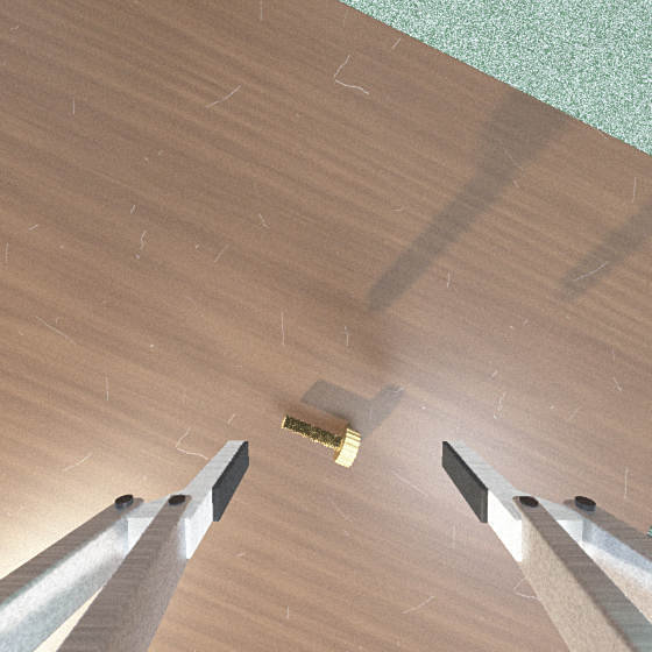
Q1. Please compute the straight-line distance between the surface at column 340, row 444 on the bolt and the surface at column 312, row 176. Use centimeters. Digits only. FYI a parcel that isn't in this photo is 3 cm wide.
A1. 14.3

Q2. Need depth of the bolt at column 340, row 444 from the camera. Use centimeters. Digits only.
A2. 16.6

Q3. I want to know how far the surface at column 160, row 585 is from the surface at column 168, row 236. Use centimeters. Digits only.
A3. 15.3

